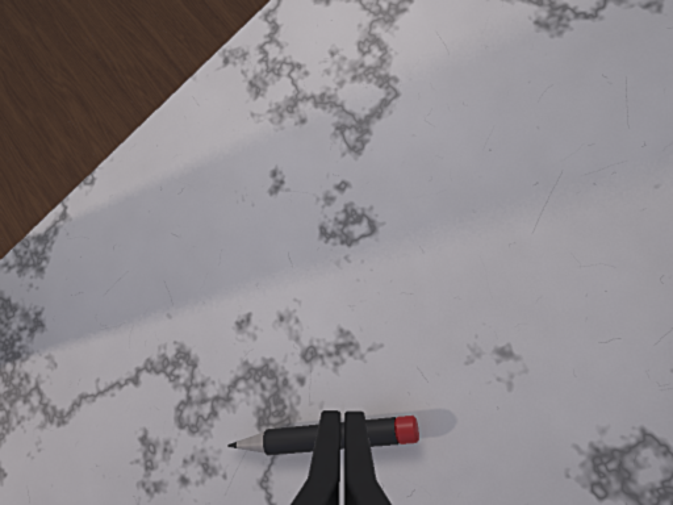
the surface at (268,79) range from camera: 27 cm.
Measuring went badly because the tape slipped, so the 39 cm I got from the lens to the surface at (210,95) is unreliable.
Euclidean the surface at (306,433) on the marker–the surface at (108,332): 12 cm.
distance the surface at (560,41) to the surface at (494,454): 18 cm.
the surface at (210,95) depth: 27 cm.
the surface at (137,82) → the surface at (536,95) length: 120 cm.
